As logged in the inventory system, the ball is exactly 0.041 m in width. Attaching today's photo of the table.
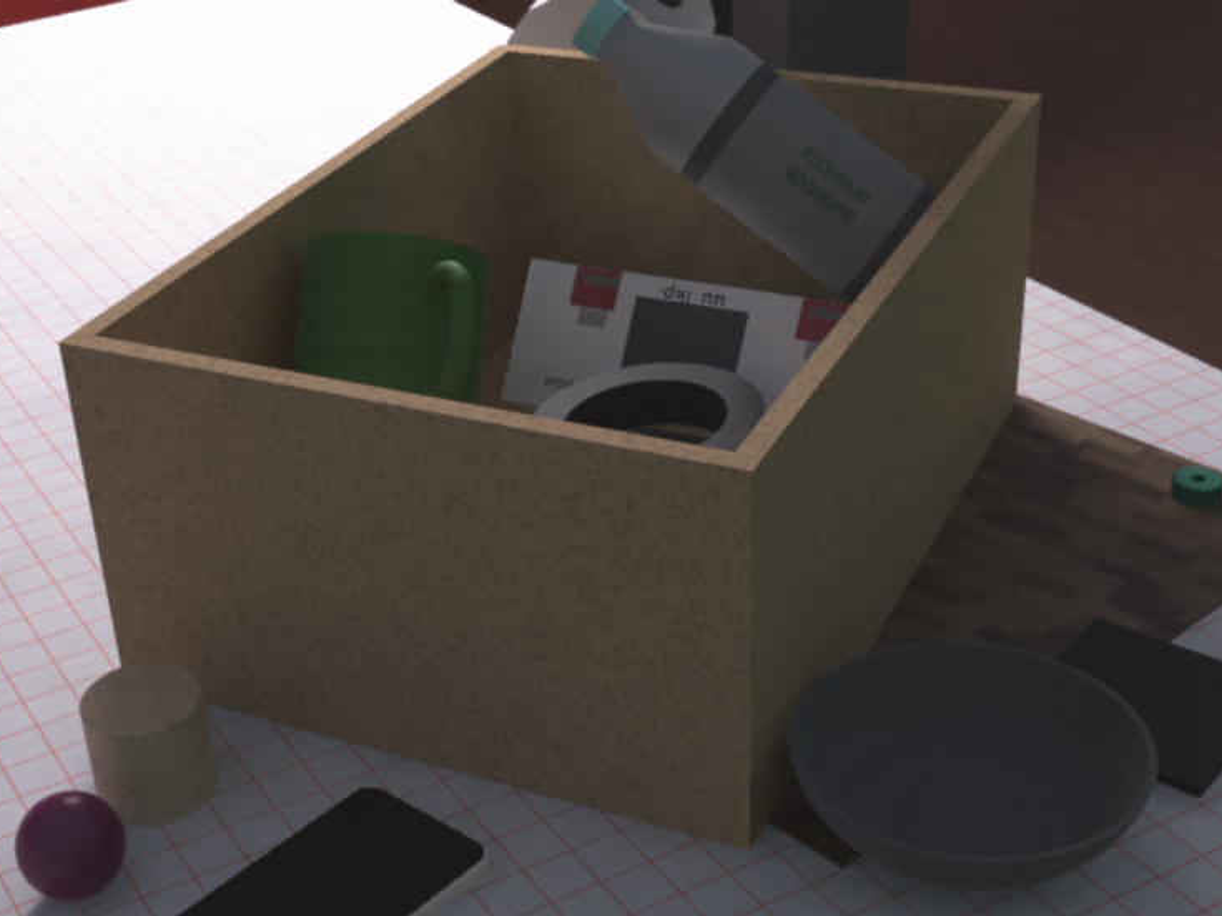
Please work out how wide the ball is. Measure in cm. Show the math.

True span = 4.1 cm (as stated)
Answer: 4.1 cm
